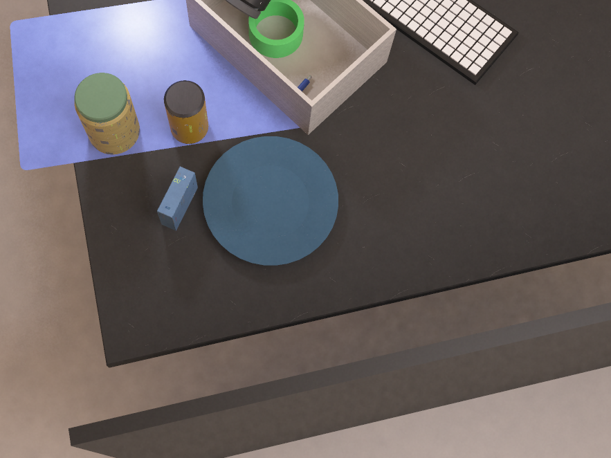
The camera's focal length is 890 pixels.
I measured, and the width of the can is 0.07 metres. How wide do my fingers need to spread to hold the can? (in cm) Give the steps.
True size = 7.0 cm (as stated)
Answer: 7.0 cm
